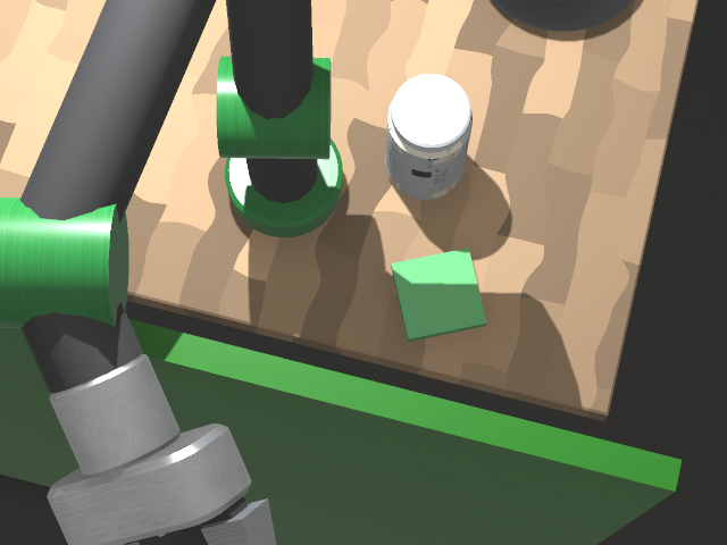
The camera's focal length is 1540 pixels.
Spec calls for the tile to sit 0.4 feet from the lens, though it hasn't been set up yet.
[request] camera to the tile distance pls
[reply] 4.3 feet
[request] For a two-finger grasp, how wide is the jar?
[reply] 0.2 feet
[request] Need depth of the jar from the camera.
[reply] 4 feet
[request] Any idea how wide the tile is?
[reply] 0.2 feet
